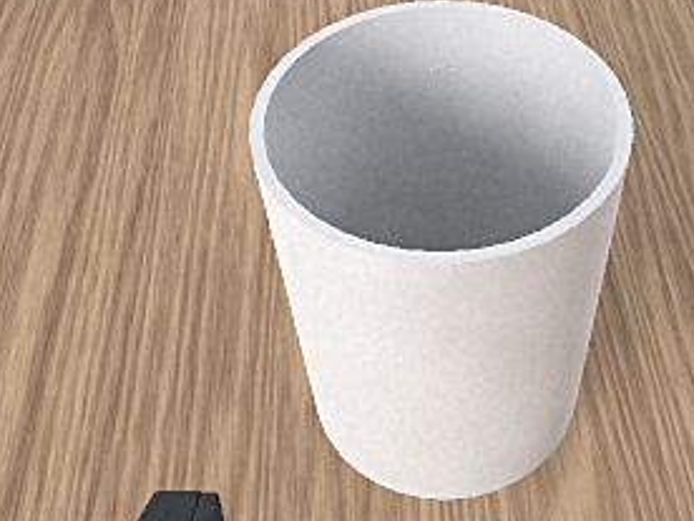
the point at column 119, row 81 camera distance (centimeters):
40
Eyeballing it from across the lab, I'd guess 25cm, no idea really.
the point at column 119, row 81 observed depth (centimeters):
40
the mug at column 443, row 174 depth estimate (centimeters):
27
